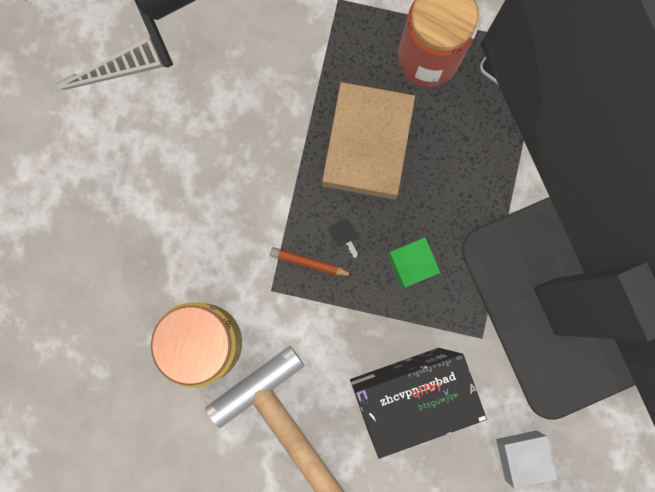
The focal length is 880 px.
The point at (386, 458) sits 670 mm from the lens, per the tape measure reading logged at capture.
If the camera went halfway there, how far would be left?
335 mm.
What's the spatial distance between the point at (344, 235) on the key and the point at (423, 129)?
~105 mm.
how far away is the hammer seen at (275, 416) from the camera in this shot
~654 mm.
